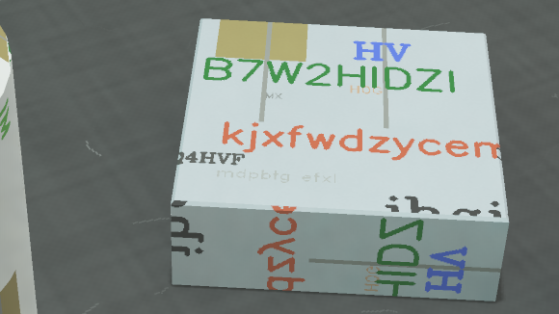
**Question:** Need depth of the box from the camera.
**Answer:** 35.5 centimetres.

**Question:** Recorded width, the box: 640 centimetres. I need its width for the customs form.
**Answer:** I think there's been a mix-up: it looks like 8.1 centimetres, not 640 centimetres.

